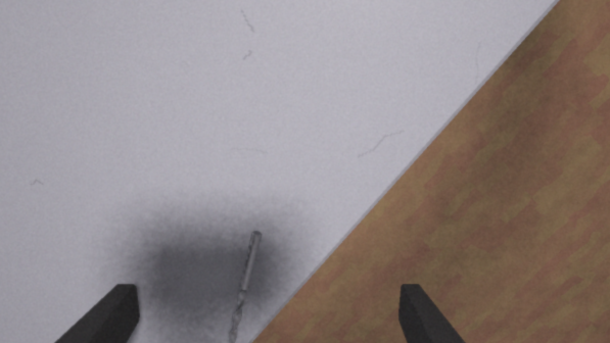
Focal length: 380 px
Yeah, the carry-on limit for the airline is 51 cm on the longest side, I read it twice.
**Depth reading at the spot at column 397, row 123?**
12.5 cm

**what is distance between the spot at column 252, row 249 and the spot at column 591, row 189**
104.9 cm

